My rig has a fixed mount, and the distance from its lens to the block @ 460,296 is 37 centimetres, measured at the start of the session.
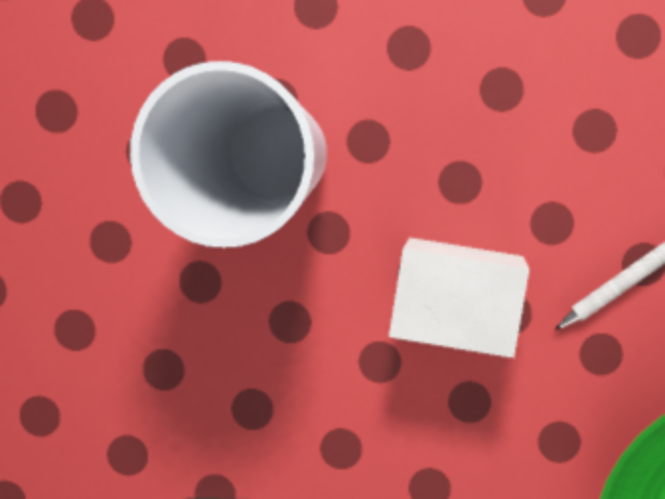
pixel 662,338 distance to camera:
40.1 centimetres
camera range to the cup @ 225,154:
41 centimetres
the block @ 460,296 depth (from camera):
37 centimetres
